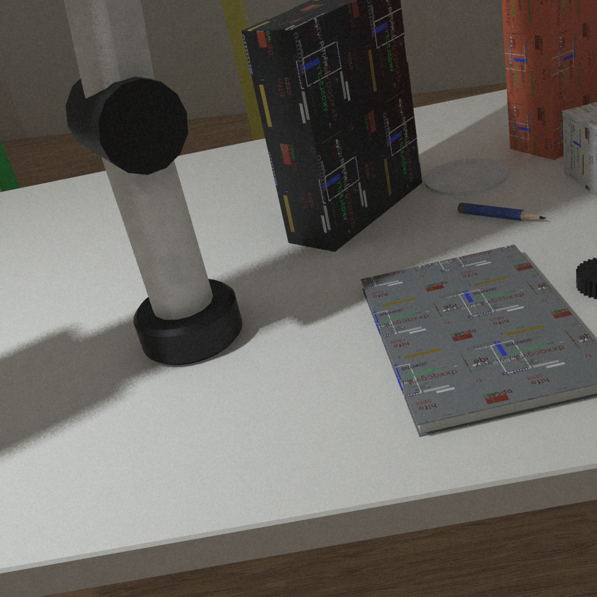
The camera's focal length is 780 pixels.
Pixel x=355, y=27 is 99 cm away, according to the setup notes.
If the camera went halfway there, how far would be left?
That comes to 49.5 cm.
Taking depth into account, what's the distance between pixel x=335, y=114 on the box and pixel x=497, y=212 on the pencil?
It comes to 25 cm.
